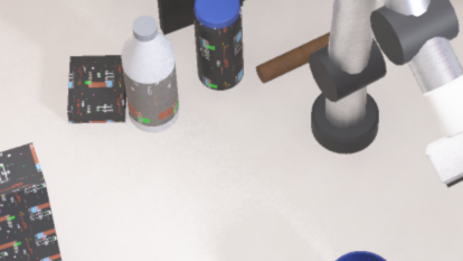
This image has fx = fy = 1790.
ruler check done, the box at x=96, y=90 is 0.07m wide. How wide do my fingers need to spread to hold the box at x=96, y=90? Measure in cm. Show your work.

Actual span ≈ 7.0 cm (as stated)
No estimate is needed, so the answer is 7.0 cm.
